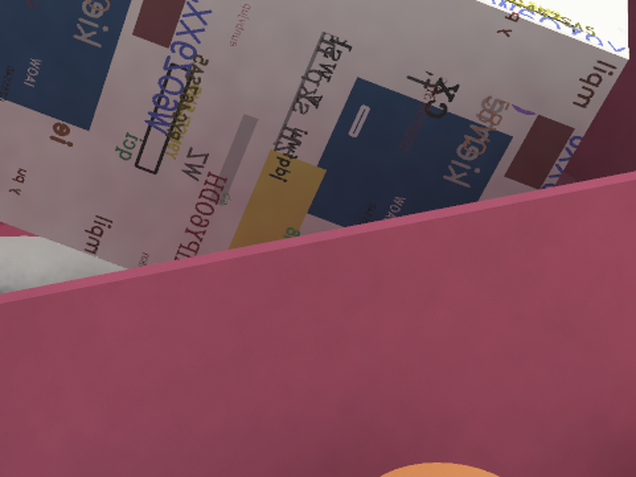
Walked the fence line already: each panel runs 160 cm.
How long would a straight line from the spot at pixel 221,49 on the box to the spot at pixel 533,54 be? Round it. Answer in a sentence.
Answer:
It comes to 13 cm.
